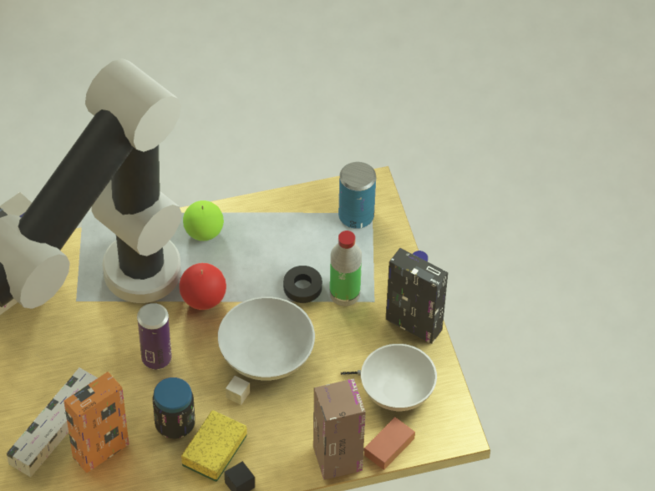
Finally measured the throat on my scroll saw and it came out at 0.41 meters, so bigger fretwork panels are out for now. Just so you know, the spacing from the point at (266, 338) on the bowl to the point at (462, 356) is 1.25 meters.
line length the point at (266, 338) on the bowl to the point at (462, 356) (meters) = 1.25
